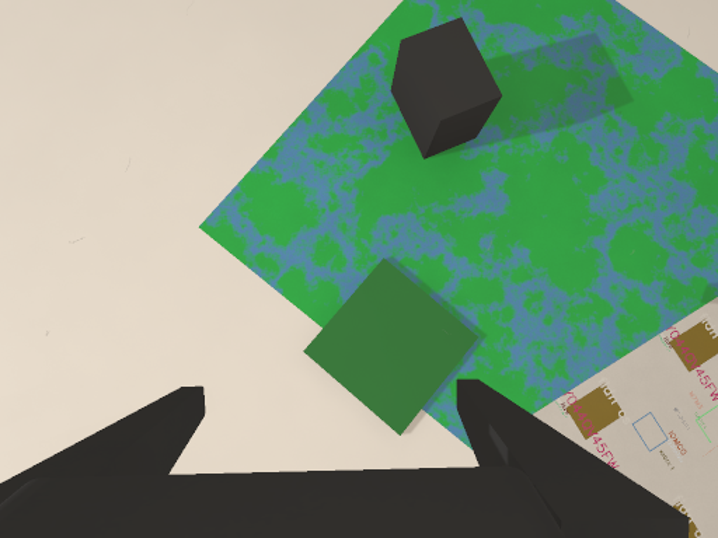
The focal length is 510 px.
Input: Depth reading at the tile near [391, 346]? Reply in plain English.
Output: It's roughly 25.4cm from the lens.
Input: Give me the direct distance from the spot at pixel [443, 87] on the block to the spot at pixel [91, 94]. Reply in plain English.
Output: My estimate is 18.7cm.
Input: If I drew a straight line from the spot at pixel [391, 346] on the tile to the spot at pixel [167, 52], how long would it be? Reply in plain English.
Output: Roughly 20.1cm in a straight line.
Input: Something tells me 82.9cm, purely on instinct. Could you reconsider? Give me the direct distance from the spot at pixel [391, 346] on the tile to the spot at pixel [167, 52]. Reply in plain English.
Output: About 20.1cm, straight-line.
